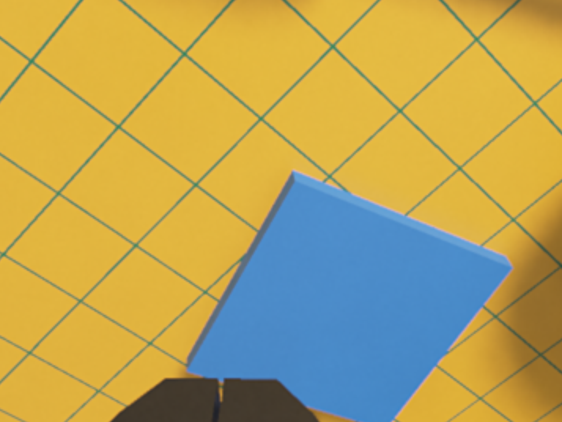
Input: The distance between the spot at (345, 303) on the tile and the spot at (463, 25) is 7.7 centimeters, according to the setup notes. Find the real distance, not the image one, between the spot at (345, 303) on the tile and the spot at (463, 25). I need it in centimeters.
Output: 7.7
